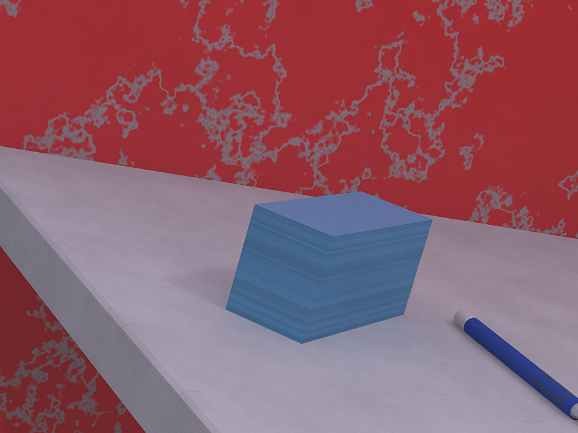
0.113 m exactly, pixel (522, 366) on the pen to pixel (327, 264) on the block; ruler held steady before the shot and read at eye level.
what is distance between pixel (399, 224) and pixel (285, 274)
about 0.074 m
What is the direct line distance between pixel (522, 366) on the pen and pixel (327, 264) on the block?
0.113 m
